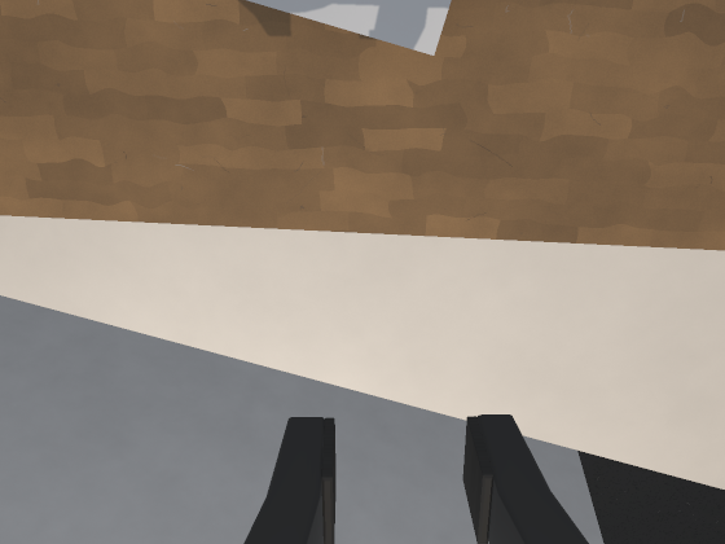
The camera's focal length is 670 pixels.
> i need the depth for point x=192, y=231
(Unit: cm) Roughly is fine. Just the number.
41
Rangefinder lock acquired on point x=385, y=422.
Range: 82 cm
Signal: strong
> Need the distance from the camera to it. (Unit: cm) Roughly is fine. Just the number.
82
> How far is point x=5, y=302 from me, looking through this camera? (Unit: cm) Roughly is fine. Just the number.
82
